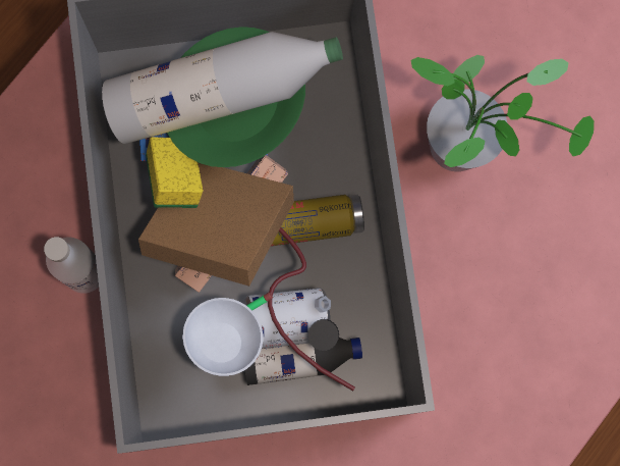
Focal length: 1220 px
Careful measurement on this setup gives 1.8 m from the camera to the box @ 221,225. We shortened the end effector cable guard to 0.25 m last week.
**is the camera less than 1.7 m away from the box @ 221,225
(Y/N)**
N

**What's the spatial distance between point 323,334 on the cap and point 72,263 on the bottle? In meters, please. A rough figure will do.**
About 0.4 m

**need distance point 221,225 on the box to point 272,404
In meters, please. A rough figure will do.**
About 0.3 m

